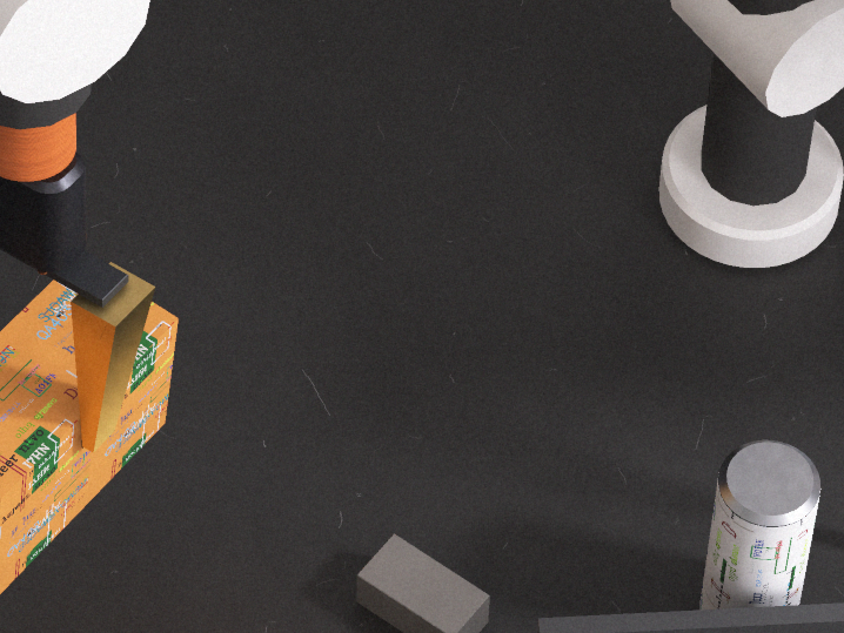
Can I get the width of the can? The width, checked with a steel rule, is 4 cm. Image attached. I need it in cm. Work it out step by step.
True size ≈ 4.0 cm (from the question)
No estimate is needed, so the answer is 4.0 cm.
